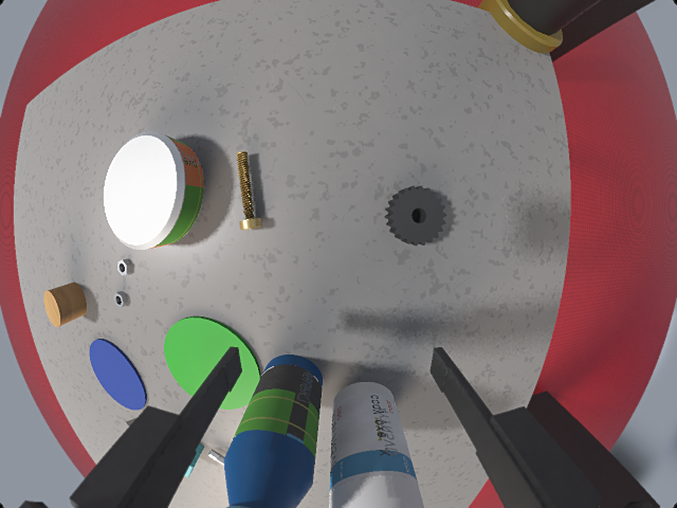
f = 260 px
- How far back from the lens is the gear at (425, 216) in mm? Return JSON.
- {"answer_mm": 159}
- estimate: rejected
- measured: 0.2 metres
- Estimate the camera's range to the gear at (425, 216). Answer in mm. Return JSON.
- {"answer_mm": 200}
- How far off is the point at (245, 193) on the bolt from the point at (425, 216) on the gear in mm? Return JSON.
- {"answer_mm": 149}
